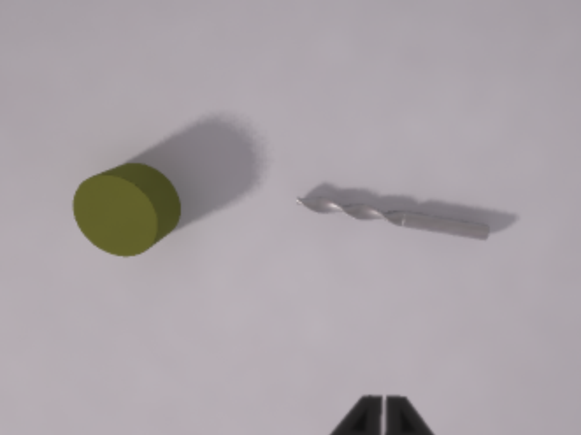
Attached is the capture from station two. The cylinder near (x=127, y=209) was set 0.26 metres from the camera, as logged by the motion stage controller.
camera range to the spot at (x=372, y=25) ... 0.23 metres
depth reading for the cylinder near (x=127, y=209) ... 0.26 metres
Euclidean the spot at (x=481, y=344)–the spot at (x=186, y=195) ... 0.18 metres
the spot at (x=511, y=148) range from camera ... 0.23 metres
